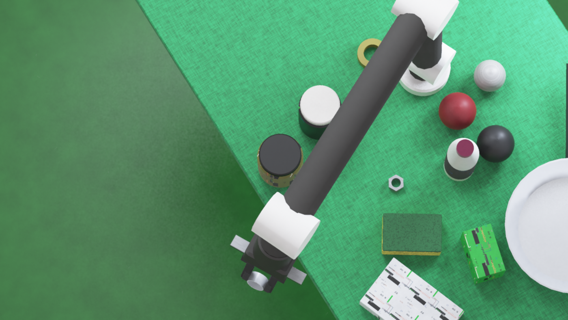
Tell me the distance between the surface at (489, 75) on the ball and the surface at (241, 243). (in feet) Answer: Around 2.1 ft, point to point.
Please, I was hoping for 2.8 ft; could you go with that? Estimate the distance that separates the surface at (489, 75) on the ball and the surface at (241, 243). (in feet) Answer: Roughly 2.1 ft.
